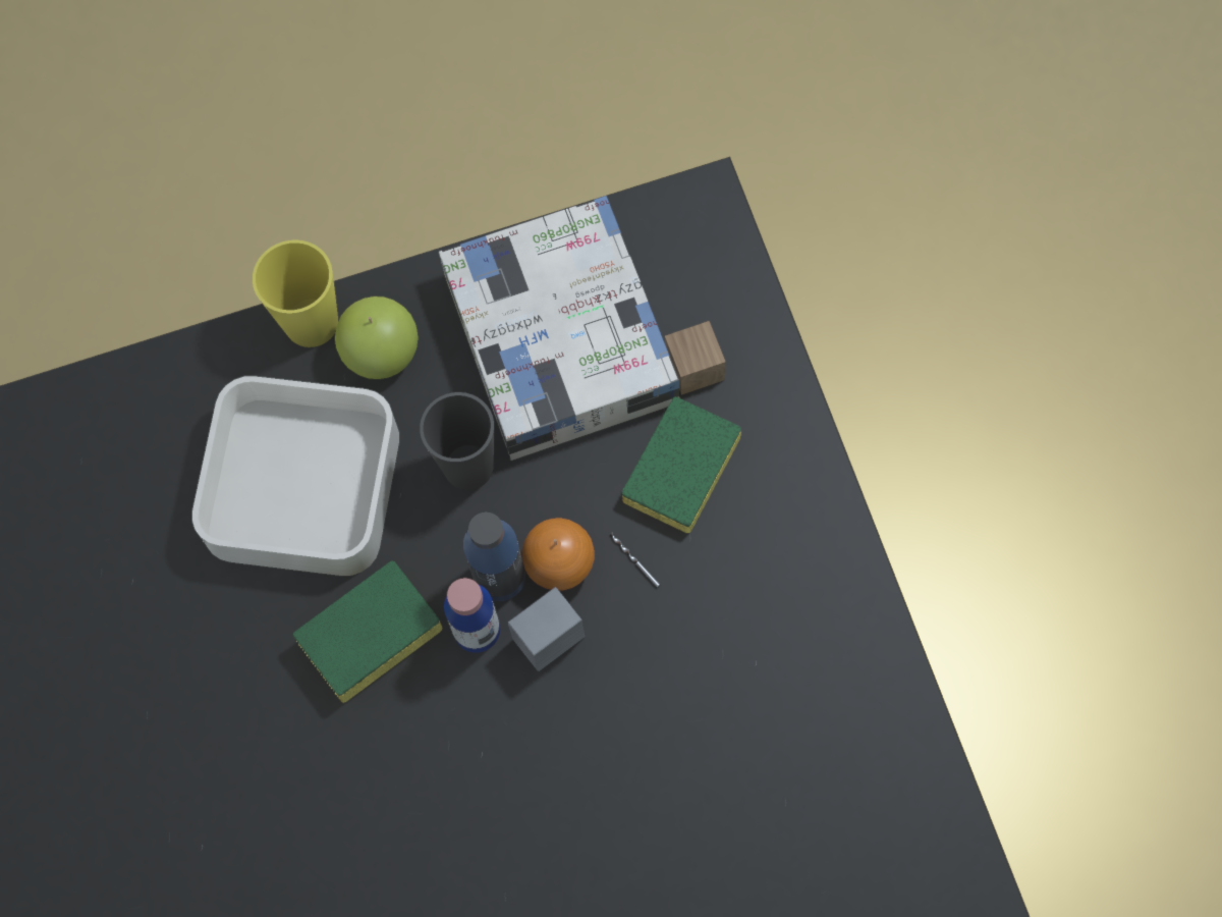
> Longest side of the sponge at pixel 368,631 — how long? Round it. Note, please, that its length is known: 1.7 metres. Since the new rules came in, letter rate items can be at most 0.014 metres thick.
Roughly 0.1 metres. The 1.7 metres figure must have the wrong number or unit.
